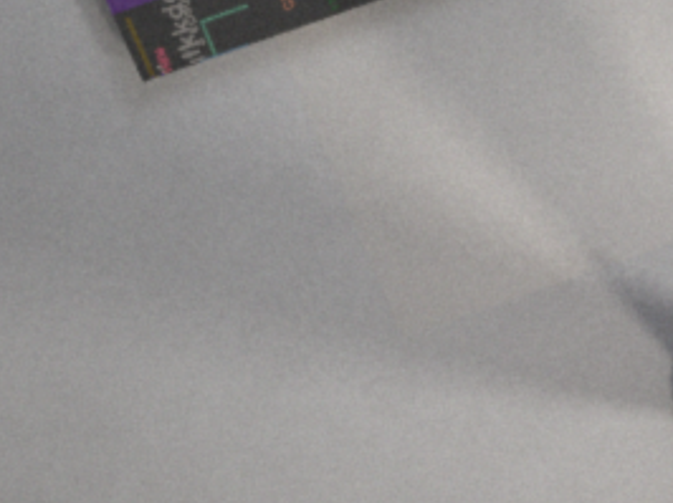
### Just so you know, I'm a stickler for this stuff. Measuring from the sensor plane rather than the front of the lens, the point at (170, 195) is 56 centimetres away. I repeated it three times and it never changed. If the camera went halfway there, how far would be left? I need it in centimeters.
28 centimetres

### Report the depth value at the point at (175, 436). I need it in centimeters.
64.7 centimetres

